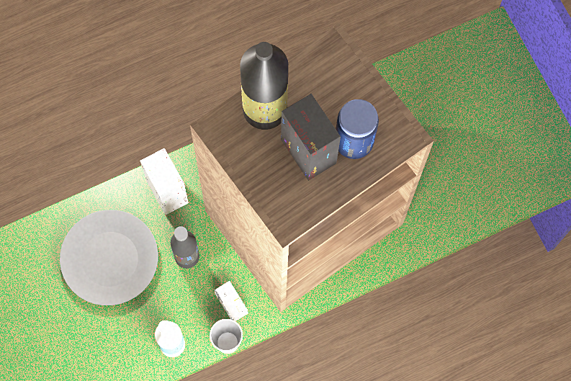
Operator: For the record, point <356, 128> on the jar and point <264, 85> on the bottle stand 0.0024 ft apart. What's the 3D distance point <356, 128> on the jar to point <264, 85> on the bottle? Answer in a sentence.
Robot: That 0.0024 ft doesn't fit this picture. I'd estimate 0.7 ft.
